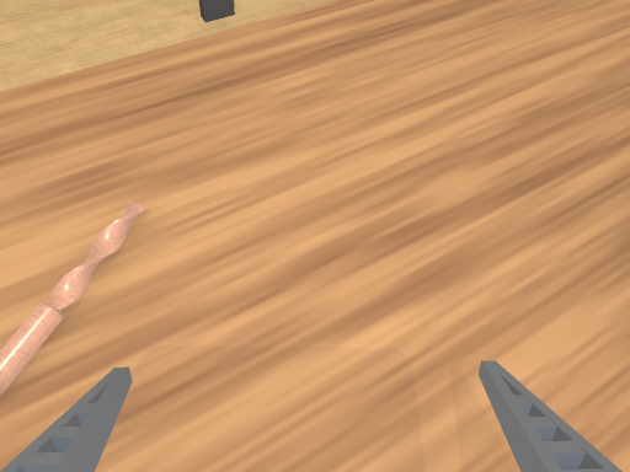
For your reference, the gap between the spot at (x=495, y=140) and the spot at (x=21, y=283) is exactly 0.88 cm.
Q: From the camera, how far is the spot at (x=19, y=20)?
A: 138 cm
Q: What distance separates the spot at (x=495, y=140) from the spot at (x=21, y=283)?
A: I think there's been a mix-up: it looks like 16.1 cm, not 0.88 cm.
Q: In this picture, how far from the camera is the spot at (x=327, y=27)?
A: 17.9 cm
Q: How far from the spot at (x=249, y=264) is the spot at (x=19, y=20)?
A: 171.6 cm
